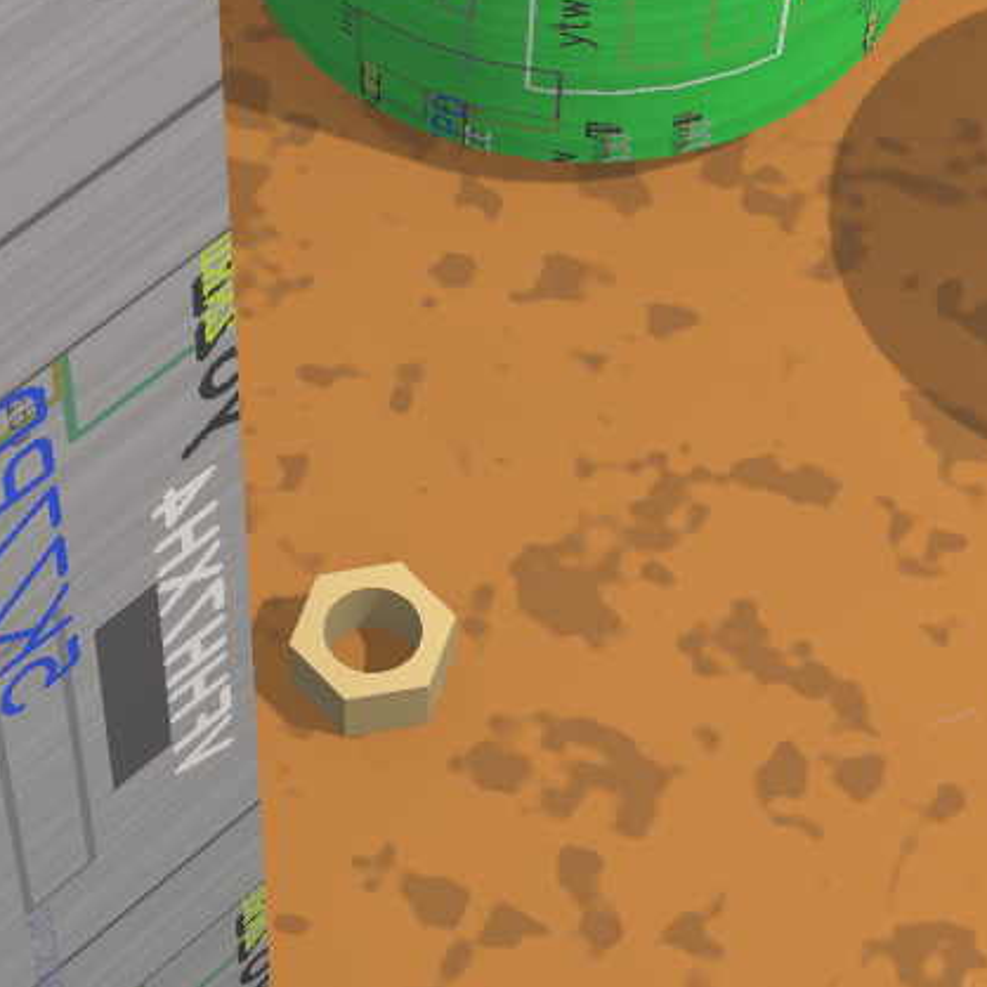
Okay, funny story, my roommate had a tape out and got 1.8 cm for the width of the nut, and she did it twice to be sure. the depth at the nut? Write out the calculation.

Actual size: about 1.8 cm (as stated)
Opposite edges: (290, 662), (454, 636)
Size in pixels = sqrt((454 - 290)^2 + (662 - 636)^2) = 166 px
Focal length: about 3620 px
Depth = focal length * actual size / size in pixels = 3620 * 1.8 / 166 = 39.3 cm
